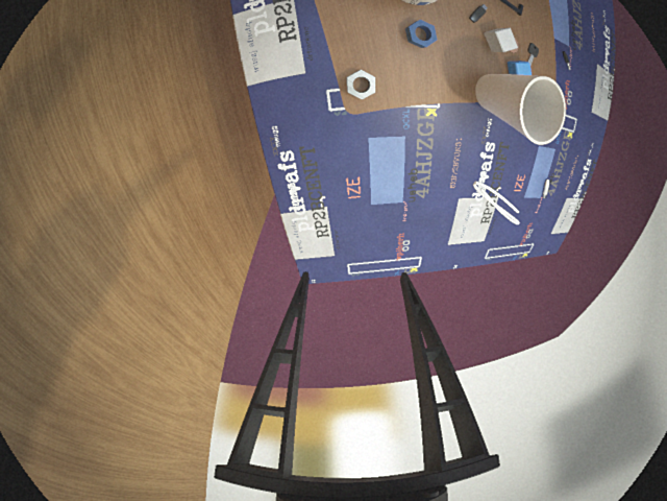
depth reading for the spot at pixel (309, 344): 2410 millimeters
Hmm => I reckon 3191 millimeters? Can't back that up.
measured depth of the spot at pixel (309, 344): 2410 millimeters
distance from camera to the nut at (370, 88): 227 millimeters
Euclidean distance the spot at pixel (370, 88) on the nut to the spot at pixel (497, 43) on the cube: 187 millimeters
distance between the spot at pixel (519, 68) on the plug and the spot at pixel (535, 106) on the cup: 62 millimeters
